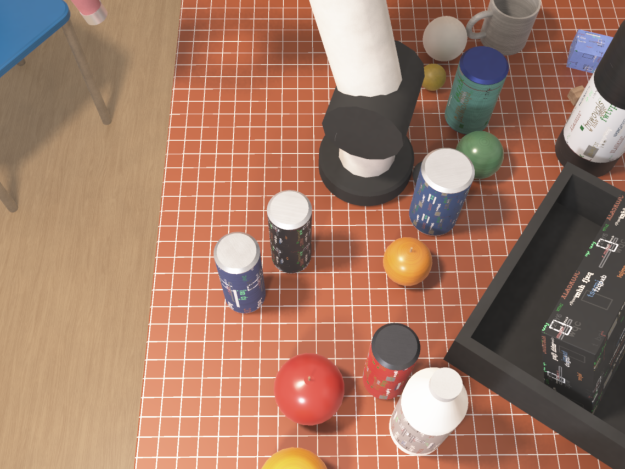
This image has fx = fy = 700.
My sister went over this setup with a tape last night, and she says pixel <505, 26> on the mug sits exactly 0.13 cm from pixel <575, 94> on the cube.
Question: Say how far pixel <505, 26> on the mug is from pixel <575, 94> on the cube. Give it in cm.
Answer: I think there's been a mix-up: it looks like 15 cm, not 0.13 cm.

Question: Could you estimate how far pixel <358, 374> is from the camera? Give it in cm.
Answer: 87 cm

